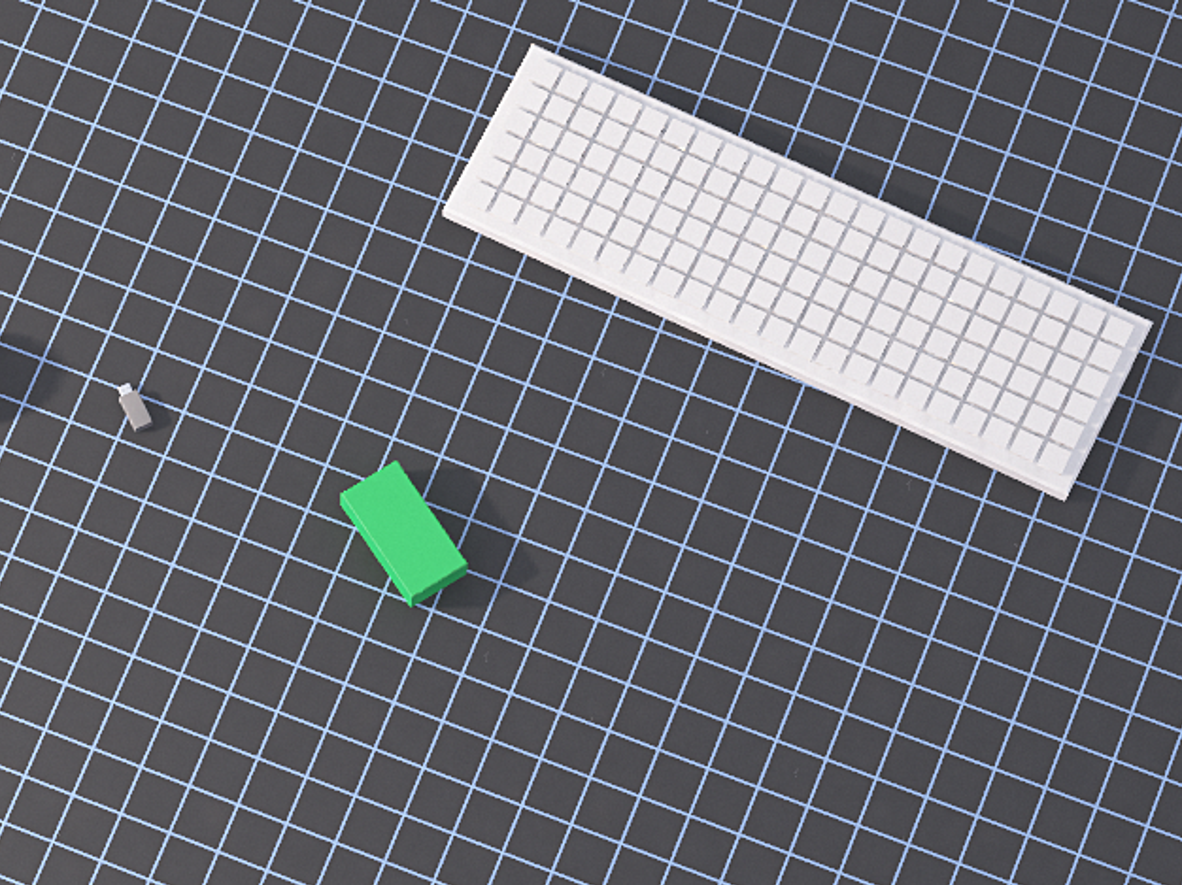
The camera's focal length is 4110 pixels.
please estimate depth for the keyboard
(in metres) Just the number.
2.61
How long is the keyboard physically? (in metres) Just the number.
0.43
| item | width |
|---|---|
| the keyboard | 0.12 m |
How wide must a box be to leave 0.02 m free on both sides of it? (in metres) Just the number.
0.16
